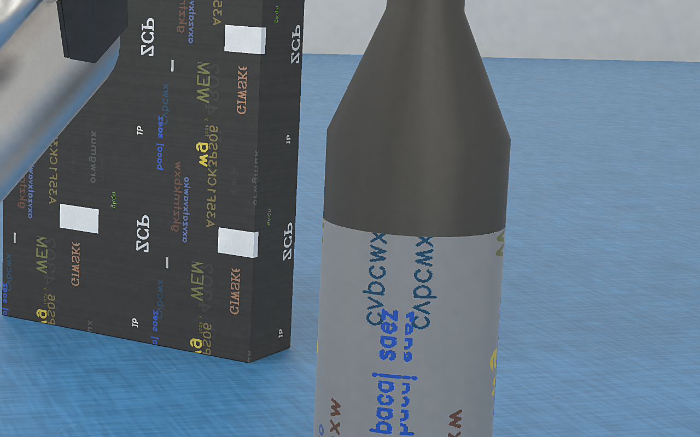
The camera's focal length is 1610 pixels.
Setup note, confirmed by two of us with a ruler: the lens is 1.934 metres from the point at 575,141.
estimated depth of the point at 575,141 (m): 1.934
